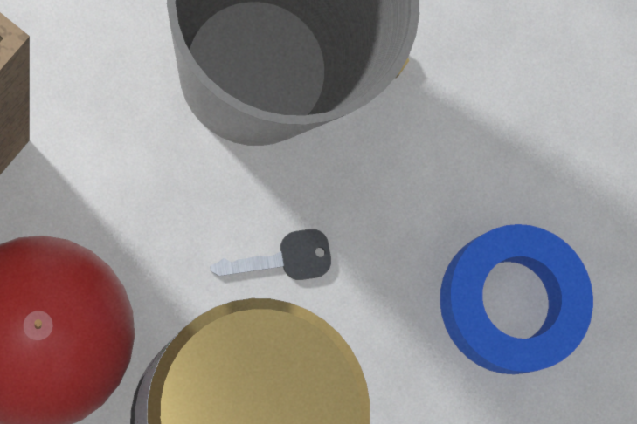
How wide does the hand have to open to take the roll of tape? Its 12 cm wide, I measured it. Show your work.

Actual span ≈ 12.0 cm (from the question)
So the width is 12.0 cm.
